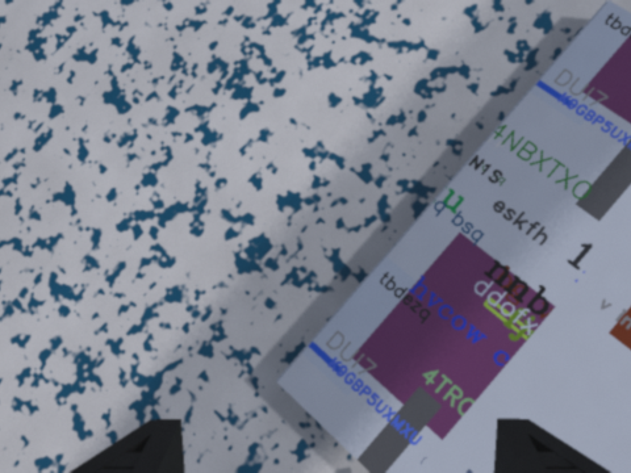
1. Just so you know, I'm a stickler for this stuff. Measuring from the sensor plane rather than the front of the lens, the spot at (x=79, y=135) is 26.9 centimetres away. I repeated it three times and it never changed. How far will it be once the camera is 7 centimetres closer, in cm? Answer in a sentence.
That comes to 19.9 centimetres.
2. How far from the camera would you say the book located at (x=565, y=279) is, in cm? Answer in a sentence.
The camera sees the book located at (x=565, y=279) at a depth of 20.3 centimetres.
